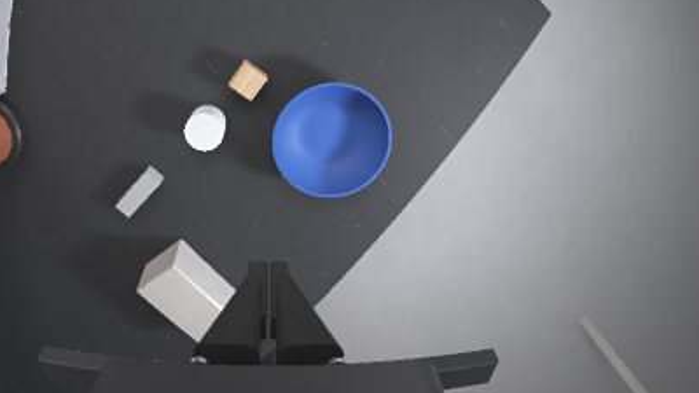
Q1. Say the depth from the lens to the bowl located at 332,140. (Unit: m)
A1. 0.447

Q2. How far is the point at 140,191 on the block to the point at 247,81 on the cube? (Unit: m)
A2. 0.168

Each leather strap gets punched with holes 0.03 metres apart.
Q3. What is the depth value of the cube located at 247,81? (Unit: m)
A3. 0.379

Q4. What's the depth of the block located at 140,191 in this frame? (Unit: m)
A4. 0.414

